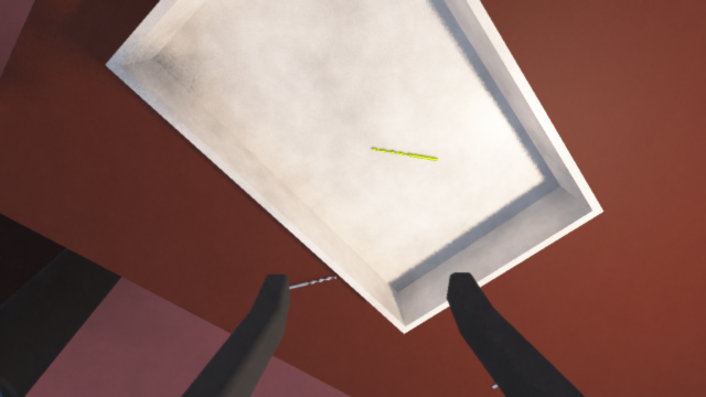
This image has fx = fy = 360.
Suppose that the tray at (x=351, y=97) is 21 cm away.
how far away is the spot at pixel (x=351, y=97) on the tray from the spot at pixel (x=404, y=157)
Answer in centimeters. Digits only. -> 5
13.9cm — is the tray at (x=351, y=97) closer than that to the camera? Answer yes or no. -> No.
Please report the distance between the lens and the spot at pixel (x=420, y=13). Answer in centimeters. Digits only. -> 19.2
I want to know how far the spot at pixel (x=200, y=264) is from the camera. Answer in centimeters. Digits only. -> 26.1
